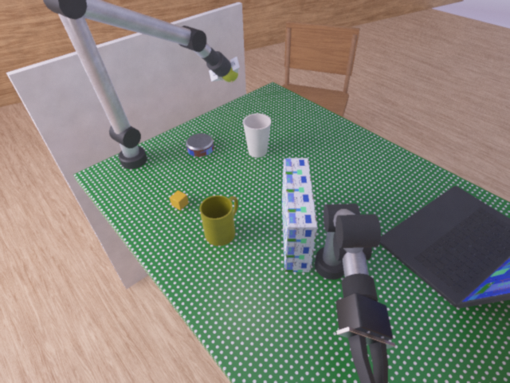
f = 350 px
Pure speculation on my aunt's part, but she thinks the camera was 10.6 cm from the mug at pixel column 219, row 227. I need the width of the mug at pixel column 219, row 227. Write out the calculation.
Depth ≈ 80.6 cm
Edges: (202, 220), (233, 220)
Apparent span = 233 − 202 = 31 px
True span = depth × apparent span ÷ focal length = 80.6 × 31 ÷ 350 = 7.1 cm
